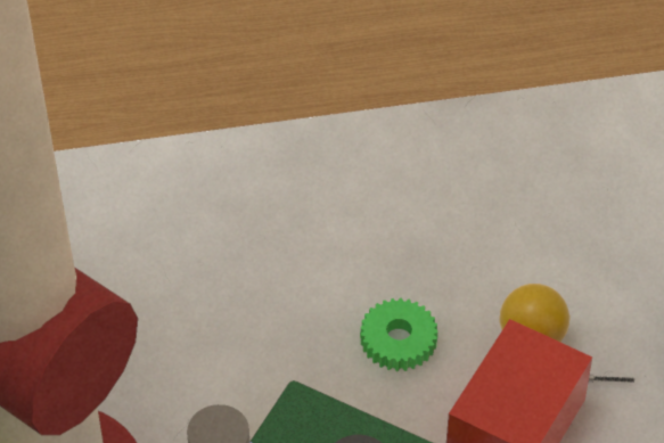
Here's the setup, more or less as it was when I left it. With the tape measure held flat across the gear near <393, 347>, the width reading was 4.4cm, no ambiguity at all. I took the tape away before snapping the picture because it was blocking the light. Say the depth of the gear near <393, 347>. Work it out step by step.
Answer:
Physical size = 4.4 cm (as stated)
Endpoints: (360, 334), (437, 334)
Size in the image = 437 − 360 = 77 px
Focal length ≈ 2020 px
Distance = focal length × physical size ÷ size in the image = 2020 × 4.4 ÷ 77 = 115.4 cm
